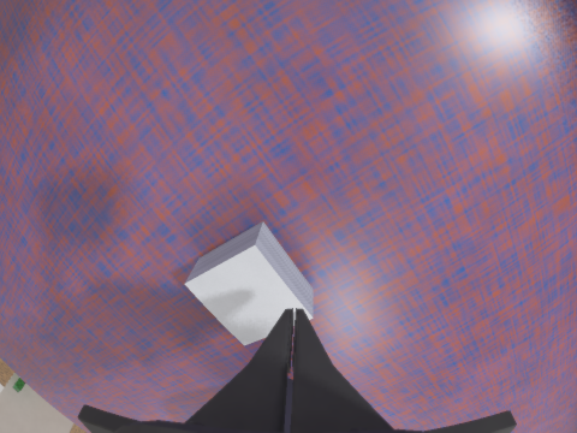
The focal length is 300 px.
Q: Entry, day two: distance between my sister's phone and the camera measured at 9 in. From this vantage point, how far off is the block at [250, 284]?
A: 6 in.
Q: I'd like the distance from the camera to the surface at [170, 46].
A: 5 in.
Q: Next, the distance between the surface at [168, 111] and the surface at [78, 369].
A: 12 in.
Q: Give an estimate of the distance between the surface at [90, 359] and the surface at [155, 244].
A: 8 in.
